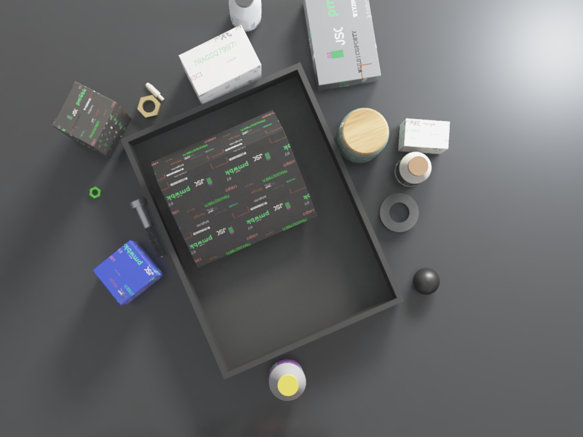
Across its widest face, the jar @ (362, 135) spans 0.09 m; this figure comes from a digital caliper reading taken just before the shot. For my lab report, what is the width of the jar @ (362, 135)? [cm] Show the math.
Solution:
Physical size ~ 9.0 cm (given)
Answer: 9.0 cm
